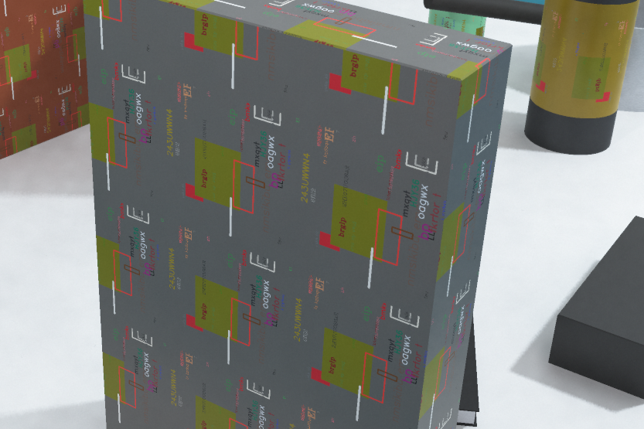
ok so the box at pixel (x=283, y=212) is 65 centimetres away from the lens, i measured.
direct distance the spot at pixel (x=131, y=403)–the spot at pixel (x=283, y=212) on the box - 24.5 centimetres
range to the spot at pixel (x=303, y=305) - 67.2 centimetres
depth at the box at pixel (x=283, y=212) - 65 centimetres
